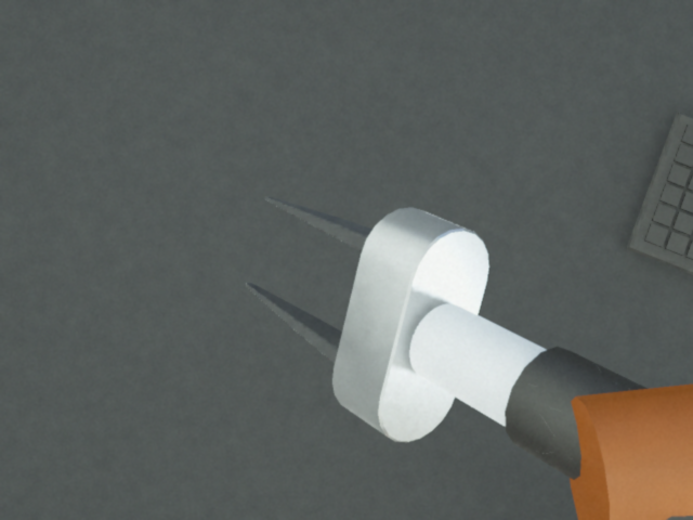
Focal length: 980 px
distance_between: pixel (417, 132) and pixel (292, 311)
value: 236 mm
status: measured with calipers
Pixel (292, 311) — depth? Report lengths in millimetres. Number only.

426

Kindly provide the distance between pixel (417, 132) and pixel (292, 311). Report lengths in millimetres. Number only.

236

